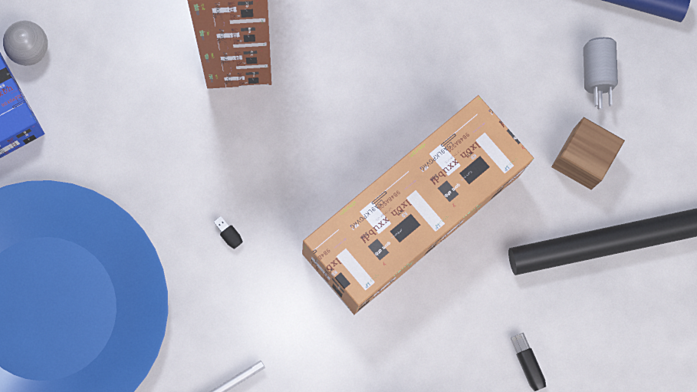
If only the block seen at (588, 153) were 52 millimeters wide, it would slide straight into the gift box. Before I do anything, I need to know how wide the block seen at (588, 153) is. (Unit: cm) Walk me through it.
Depth ≈ 106.6 cm
Edges: (566, 141), (609, 166)
Span in pixels = √((609 − 566)² + (166 − 141)²) = 50 px
Focal length ≈ 1220 px
Actual span = depth × span in pixels / focal length = 106.6 × 50 / 1220 = 4.4 cm
